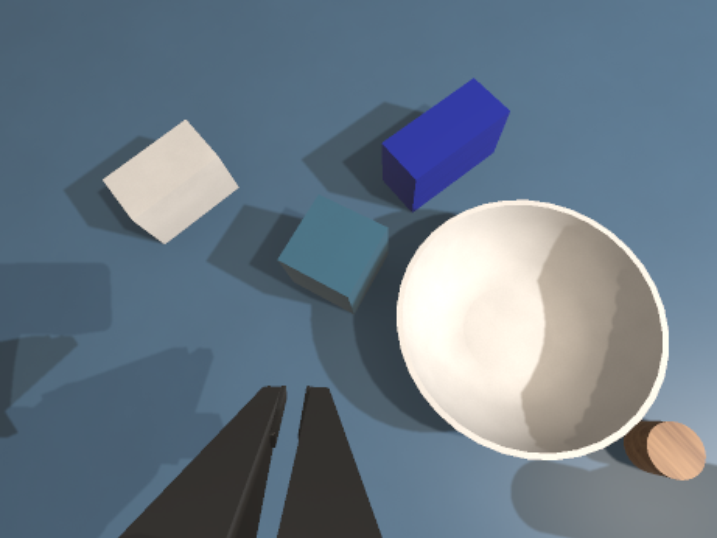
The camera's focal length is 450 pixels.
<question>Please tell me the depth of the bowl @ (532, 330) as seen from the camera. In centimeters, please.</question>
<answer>~26.7 centimetres.</answer>
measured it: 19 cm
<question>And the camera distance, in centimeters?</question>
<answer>19 centimetres.</answer>
